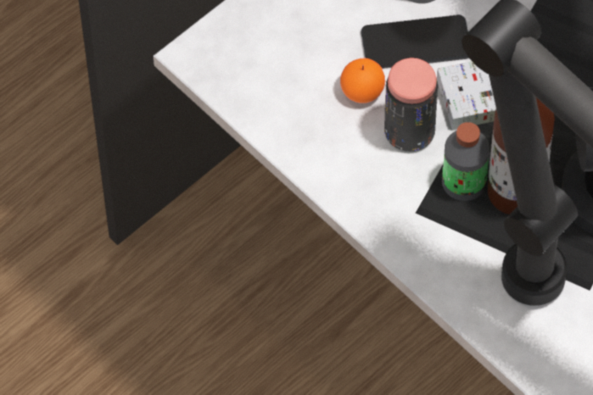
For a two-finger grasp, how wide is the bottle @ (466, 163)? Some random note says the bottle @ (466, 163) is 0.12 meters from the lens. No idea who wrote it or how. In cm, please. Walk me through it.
Depth: about 380.6 cm
Edge pixels: (444, 159), (487, 163)
Apparent size = sqrt((487 - 444)^2 + (163 - 159)^2) = 43 px
Focal length: about 2940 px
True size = depth * apparent size / focal length = 380.6 * 43 / 2940 = 5.6 cm
